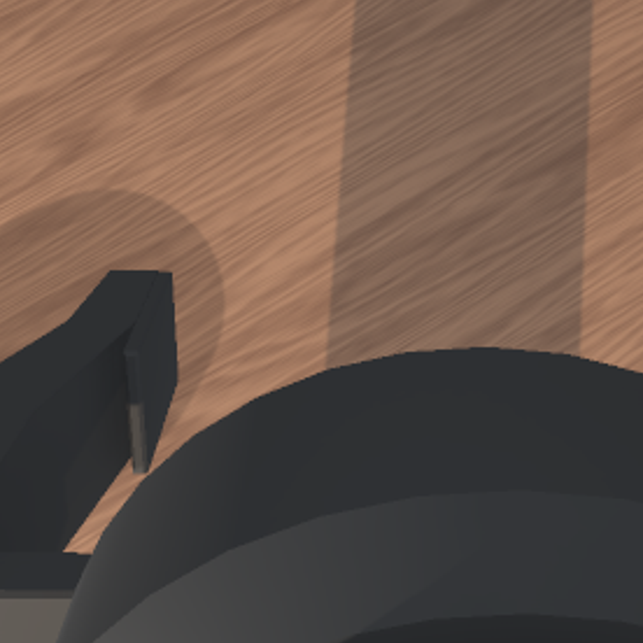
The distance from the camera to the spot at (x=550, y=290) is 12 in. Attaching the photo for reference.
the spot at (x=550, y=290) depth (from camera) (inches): 12
